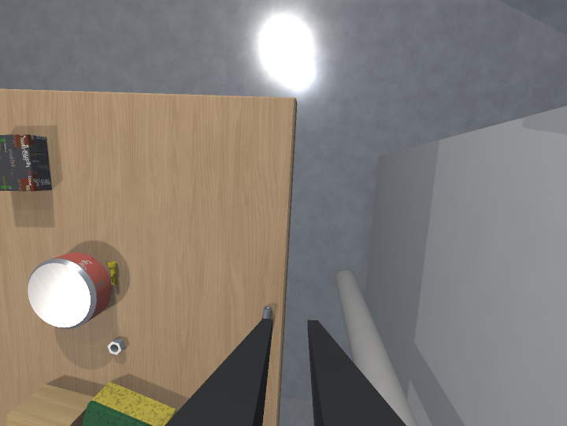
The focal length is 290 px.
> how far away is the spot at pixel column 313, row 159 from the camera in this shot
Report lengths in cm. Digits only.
124.5
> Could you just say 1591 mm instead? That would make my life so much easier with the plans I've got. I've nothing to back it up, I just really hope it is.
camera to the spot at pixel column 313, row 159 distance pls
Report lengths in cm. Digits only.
124.5
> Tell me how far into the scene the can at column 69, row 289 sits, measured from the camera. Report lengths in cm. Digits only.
32.5
